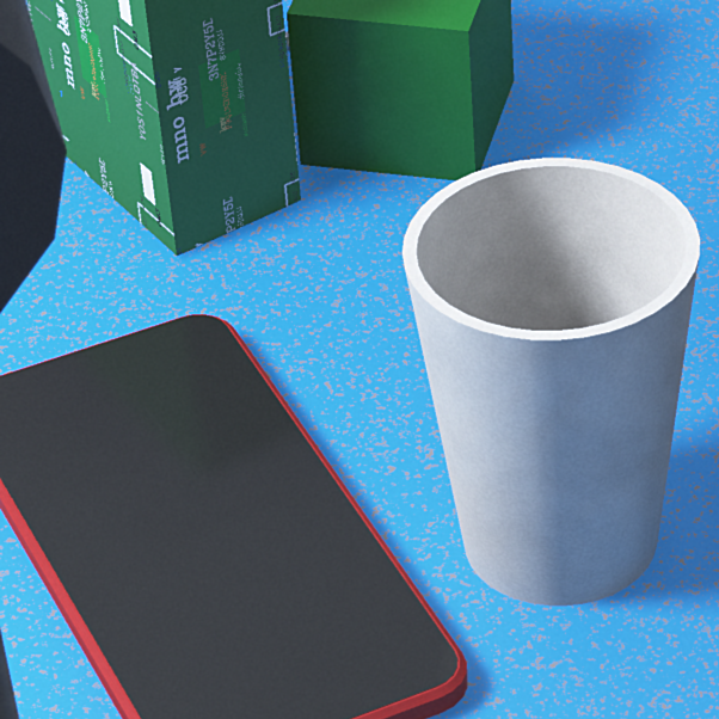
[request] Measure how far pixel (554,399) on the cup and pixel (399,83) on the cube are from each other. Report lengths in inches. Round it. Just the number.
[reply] 7
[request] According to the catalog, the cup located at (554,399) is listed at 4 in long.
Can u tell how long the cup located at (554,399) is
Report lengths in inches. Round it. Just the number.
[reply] 4
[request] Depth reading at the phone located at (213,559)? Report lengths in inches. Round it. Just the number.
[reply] 31
